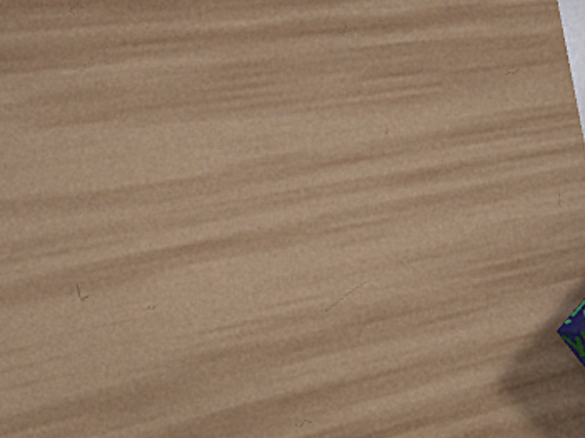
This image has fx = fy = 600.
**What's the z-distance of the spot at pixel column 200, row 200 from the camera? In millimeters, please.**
133mm

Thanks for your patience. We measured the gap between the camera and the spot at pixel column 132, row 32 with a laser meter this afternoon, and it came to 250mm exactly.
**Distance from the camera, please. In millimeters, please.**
250mm

